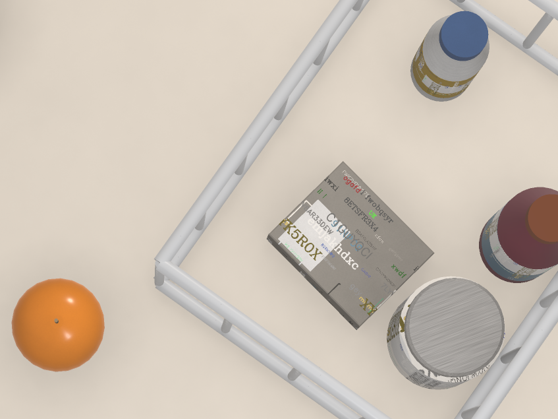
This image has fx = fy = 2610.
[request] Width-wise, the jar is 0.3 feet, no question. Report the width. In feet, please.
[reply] 0.3 feet
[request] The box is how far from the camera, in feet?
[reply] It's 8 feet away.
